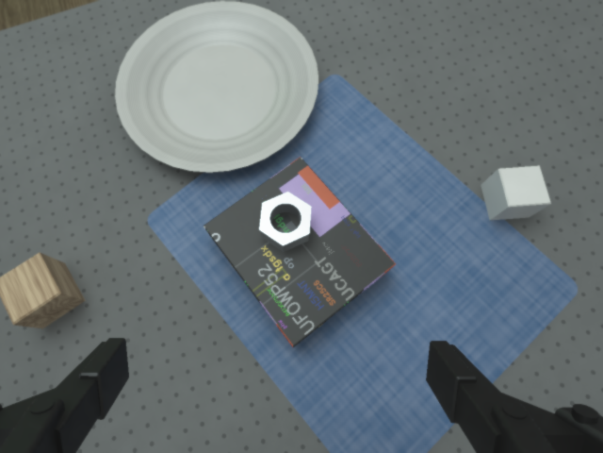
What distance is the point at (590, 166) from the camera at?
The camera sees the point at (590, 166) at a depth of 390 millimetres.
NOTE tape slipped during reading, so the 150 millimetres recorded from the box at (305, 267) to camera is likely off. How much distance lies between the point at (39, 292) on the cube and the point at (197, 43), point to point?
Measured in 3D, the distance from the point at (39, 292) on the cube to the point at (197, 43) is 289 millimetres.
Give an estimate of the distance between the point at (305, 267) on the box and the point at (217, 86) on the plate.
The distance from the point at (305, 267) on the box to the point at (217, 86) on the plate is 216 millimetres.
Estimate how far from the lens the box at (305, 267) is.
The camera sees the box at (305, 267) at a depth of 320 millimetres.
